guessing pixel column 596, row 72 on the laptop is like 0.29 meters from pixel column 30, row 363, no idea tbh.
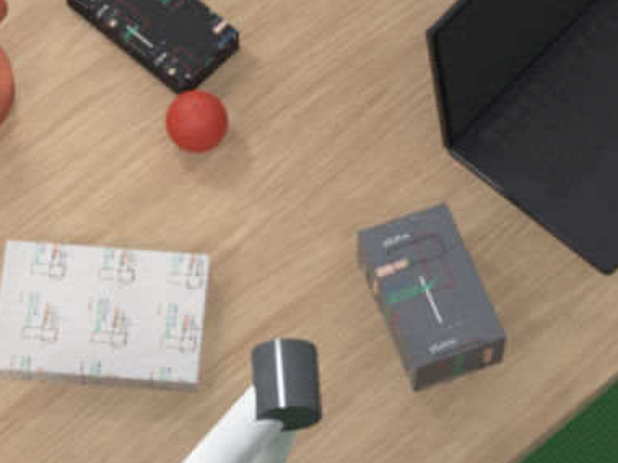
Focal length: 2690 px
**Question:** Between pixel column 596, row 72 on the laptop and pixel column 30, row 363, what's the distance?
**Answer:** 0.68 meters

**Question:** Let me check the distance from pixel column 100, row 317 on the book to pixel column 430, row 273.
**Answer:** 0.34 meters

